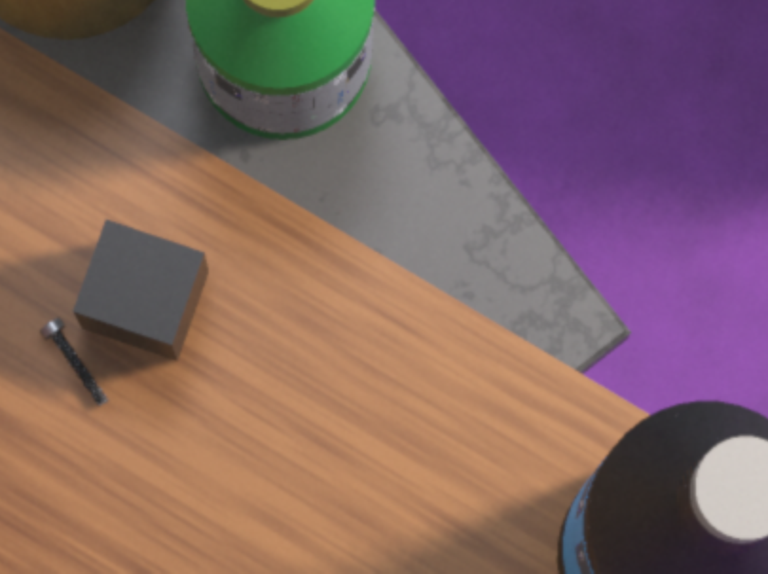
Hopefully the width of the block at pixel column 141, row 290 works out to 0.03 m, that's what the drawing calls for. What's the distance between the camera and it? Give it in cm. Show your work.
True size ≈ 4.0 cm
Opposite edges: (88, 271), (194, 308)
Apparent size = √((194 − 88)² + (308 − 271)²) = 112 px
Focal length ≈ 3780 px
Depth = focal length × true size / apparent size = 3780 × 4.0 / 112 = 135.0 cm
